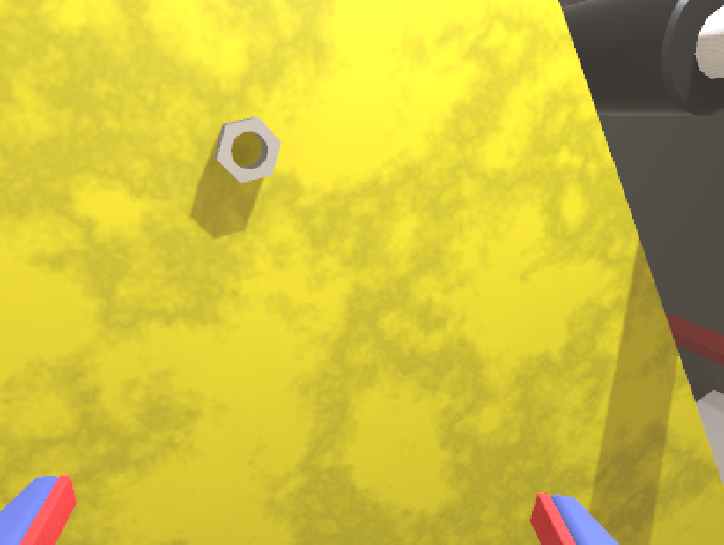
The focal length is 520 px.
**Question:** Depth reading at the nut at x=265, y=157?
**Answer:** 0.289 m

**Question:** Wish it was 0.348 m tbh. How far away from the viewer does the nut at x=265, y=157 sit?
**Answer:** 0.289 m

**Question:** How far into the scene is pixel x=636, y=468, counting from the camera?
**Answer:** 0.5 m

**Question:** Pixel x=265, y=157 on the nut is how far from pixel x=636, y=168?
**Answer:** 1.407 m

